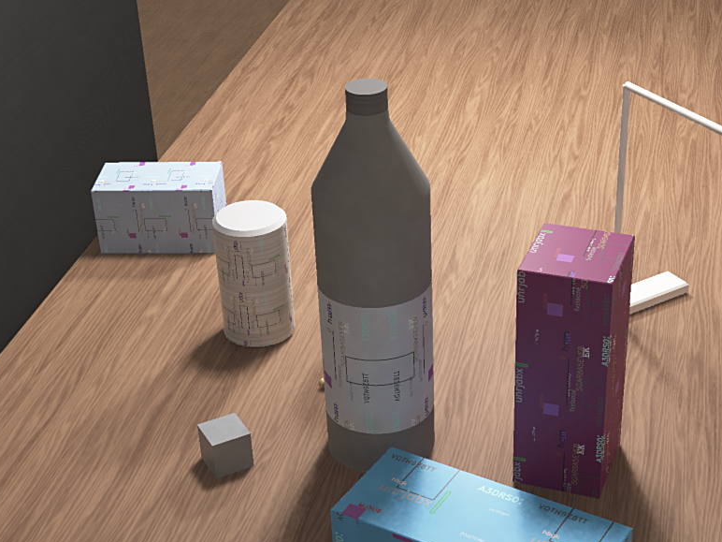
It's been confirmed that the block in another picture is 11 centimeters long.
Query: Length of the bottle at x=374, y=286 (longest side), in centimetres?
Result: 29.4 cm, roughly.
